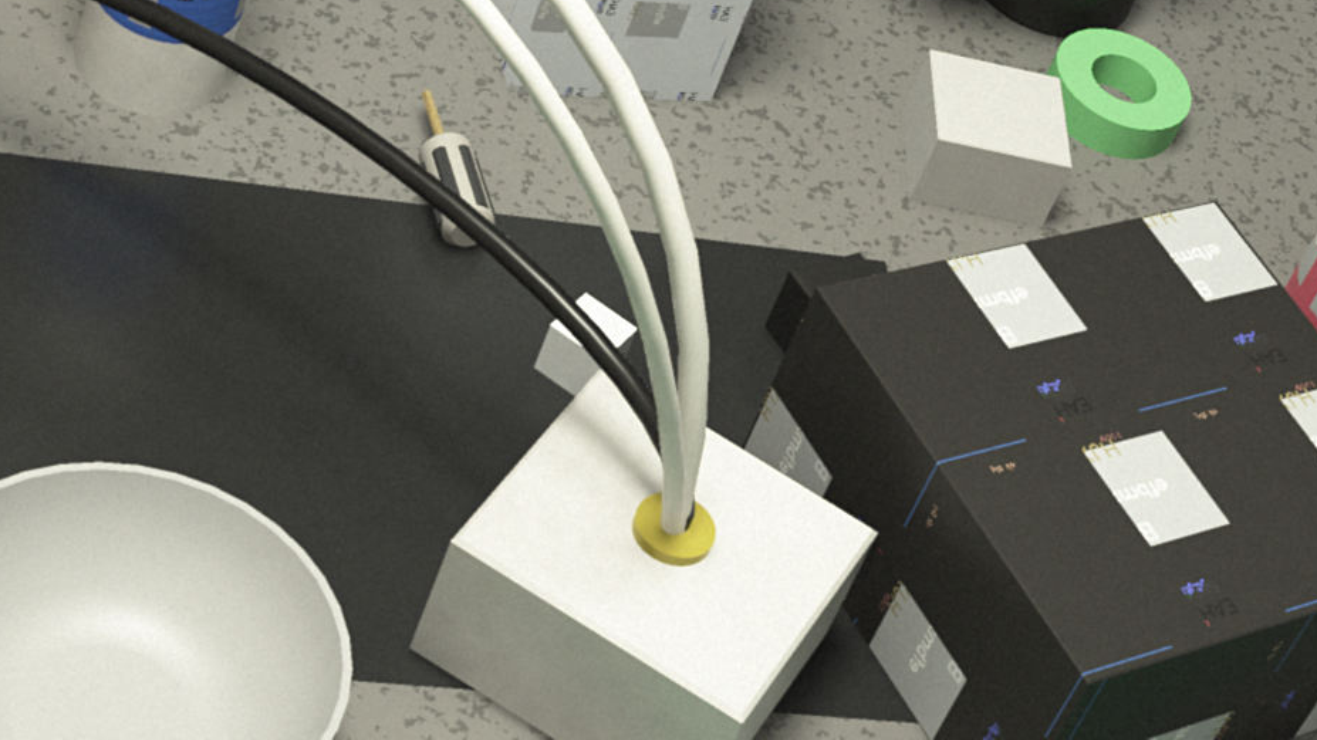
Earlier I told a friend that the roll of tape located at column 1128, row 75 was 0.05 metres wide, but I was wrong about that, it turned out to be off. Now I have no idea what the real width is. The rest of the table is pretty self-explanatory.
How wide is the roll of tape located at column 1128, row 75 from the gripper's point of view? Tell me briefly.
Just about 0.06 metres.
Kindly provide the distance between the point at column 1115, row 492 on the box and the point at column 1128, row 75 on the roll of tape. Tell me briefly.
I'd say 0.36 metres.
